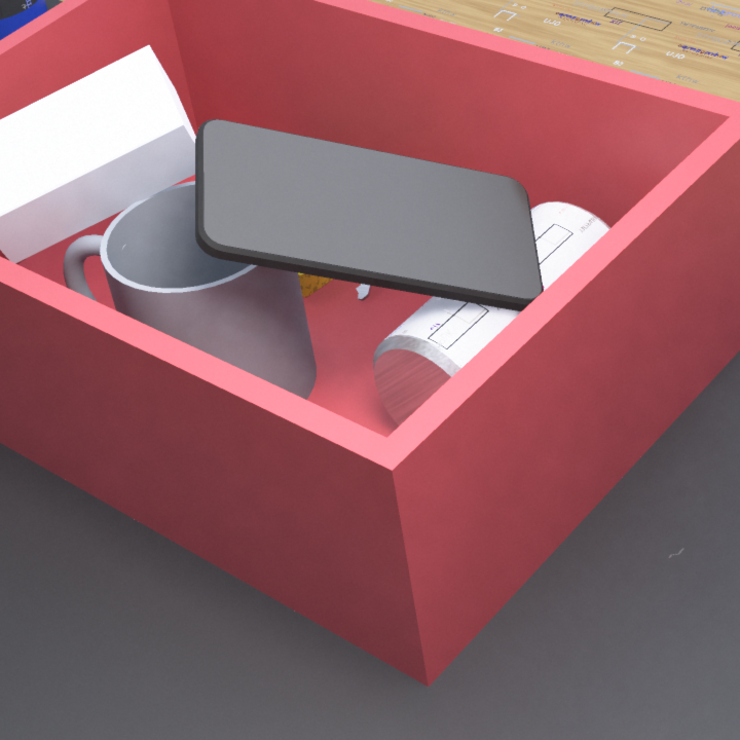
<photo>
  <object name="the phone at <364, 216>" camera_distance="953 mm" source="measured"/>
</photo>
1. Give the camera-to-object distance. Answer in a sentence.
The camera is 953 mm from the phone at <364, 216>.
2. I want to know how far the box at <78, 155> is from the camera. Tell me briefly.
1009 mm.
